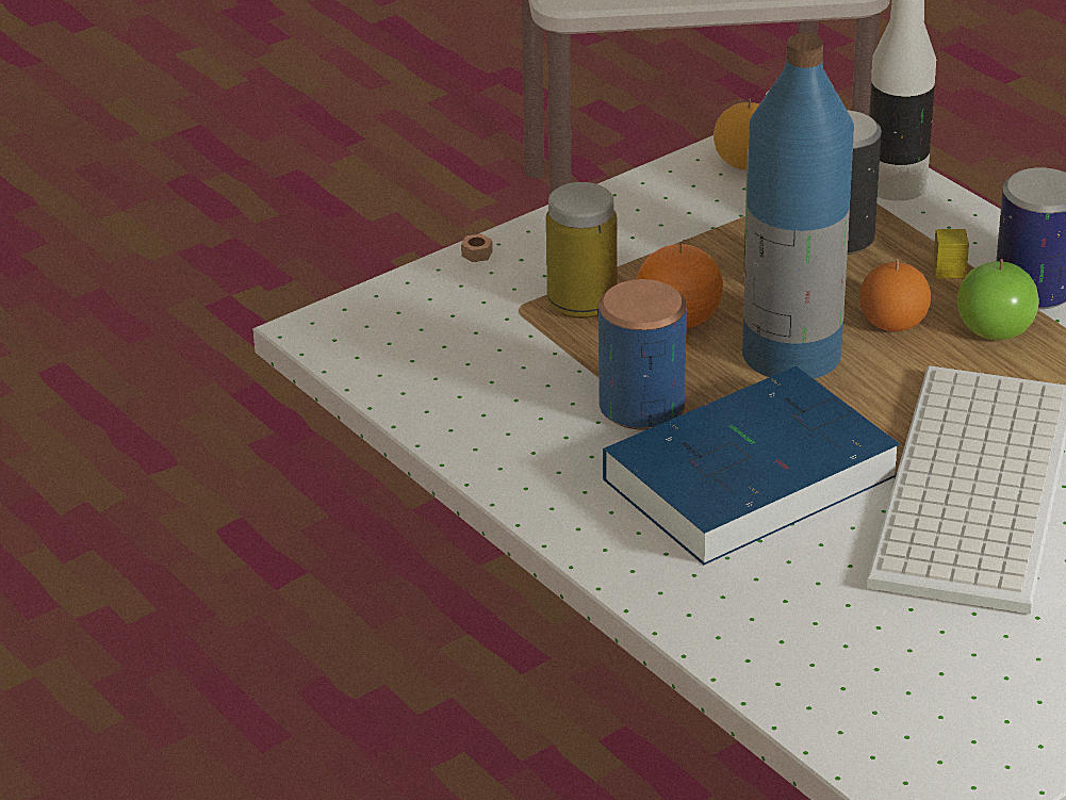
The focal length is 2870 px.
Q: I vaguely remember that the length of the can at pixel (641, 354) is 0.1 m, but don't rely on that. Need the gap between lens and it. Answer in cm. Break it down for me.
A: Real size ~ 12.7 cm
Opposite edges: (642, 279), (642, 428)
Size in pixels = 428 - 279 = 149 px
Depth = focal length * real size / size in pixels = 2870 * 12.7 / 149 = 244.6 cm
